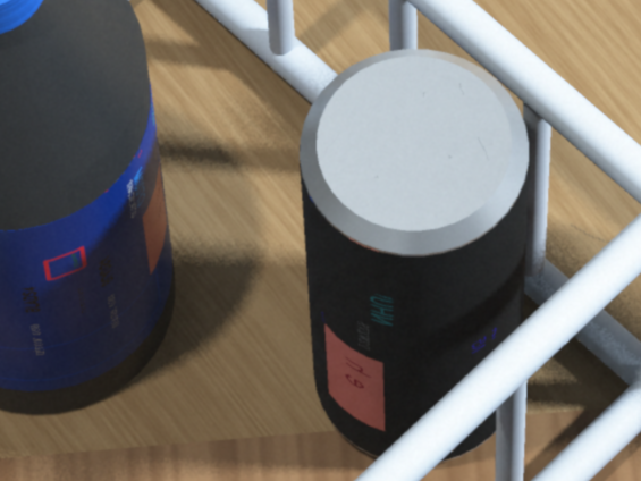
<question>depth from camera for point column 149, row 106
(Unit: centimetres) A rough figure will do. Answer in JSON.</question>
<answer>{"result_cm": 109}</answer>
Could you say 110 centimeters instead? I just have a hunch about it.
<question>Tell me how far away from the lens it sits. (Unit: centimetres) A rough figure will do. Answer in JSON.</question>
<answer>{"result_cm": 109}</answer>
